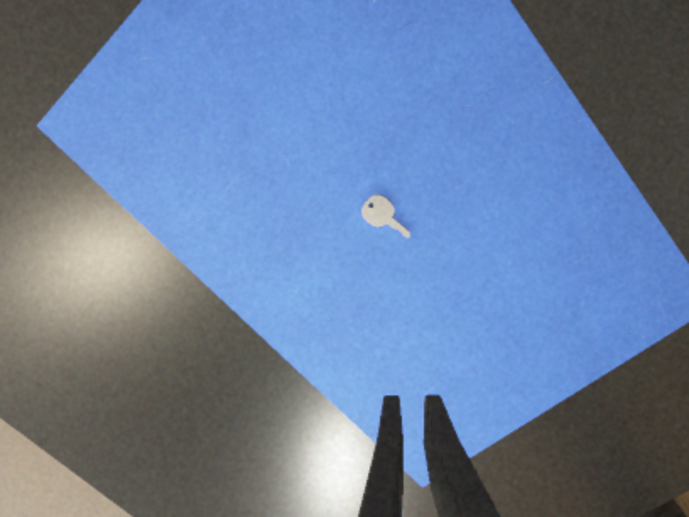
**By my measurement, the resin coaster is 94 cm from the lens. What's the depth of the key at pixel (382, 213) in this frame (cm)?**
29.7

